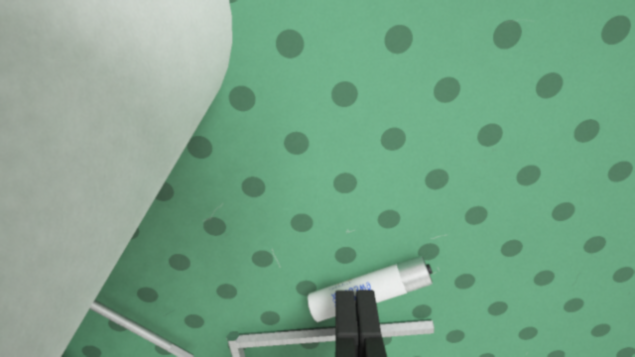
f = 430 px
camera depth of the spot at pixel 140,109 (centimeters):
5.1
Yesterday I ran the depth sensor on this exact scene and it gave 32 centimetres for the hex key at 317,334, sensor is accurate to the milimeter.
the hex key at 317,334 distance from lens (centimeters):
32
